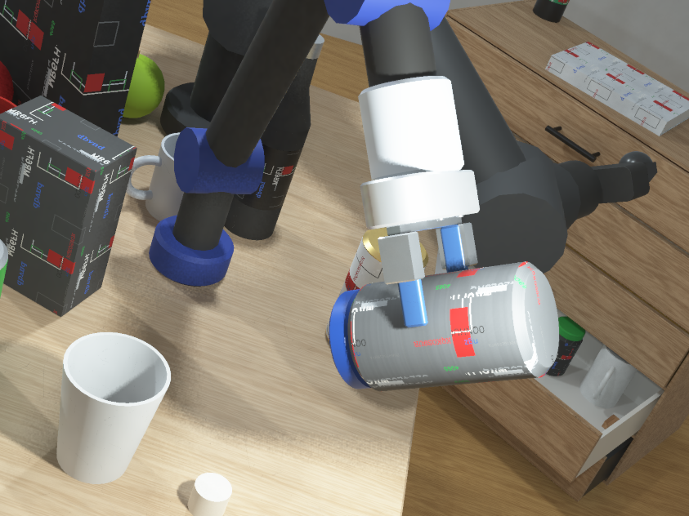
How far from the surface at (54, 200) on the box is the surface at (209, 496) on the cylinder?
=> 28.9 cm.
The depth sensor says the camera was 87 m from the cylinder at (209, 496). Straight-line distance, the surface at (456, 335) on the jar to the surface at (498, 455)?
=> 144.1 cm.
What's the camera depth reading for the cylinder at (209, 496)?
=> About 86.9 cm, going by the photo. Is 87 m a typo?
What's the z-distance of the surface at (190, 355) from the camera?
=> 103.1 cm.
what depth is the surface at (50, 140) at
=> 94.7 cm.
